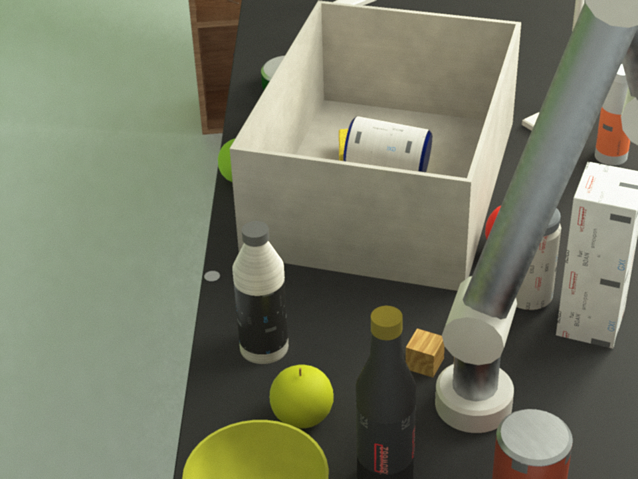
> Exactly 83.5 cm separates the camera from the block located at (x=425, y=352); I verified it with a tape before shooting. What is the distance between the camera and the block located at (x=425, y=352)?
That's given as 83.5 cm.
